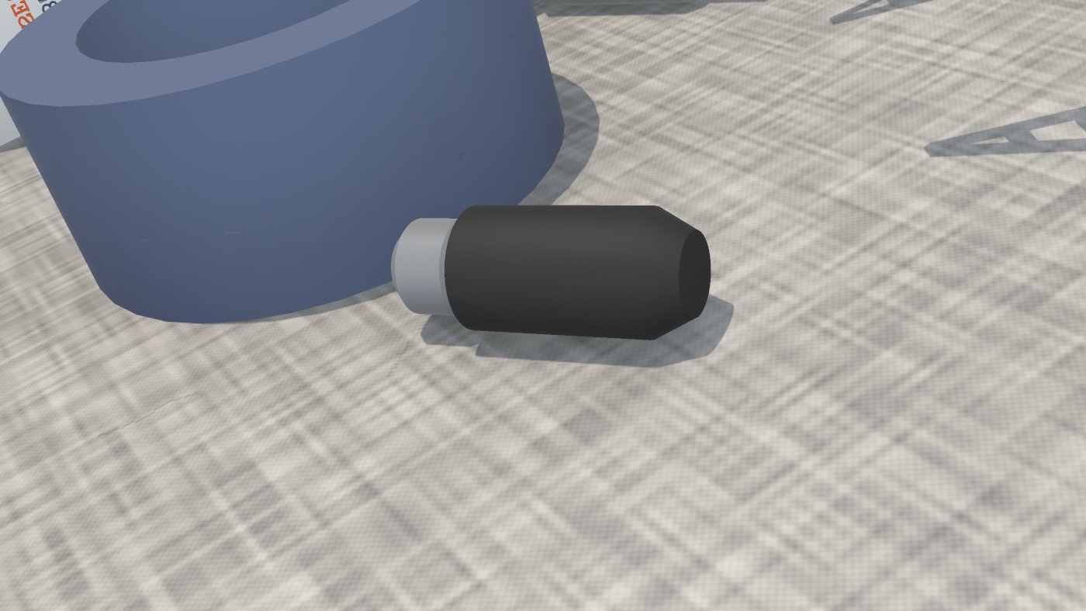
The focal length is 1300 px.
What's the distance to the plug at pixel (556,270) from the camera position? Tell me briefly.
The plug at pixel (556,270) is at a depth of 20.5 centimetres.
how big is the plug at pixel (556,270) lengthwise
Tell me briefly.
The overall length of the plug at pixel (556,270) works out to 5.4 centimetres.
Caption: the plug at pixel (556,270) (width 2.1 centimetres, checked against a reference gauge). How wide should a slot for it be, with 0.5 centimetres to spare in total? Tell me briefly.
That comes to 2.6 centimetres.
